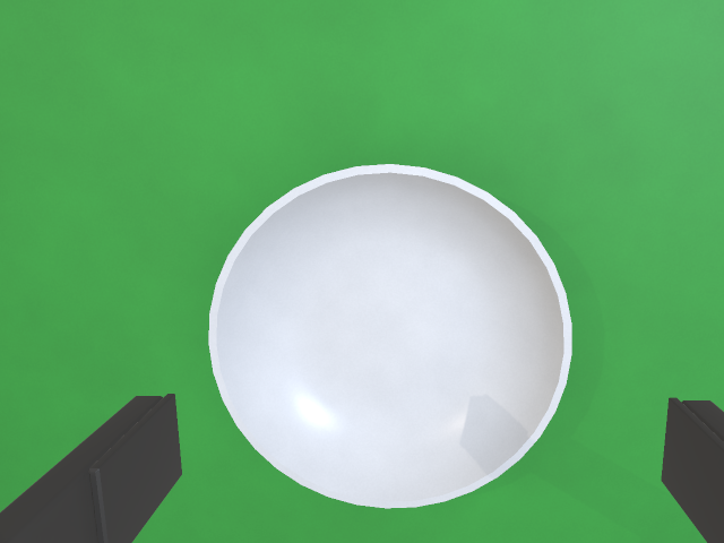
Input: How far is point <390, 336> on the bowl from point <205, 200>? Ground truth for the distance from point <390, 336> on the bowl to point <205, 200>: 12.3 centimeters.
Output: It comes to 12.3 centimeters.
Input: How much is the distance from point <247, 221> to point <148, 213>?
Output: I get 5.3 centimeters.
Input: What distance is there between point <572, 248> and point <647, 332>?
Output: 6.3 centimeters
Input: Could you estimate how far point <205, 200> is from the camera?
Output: The depth is 31.3 centimeters.
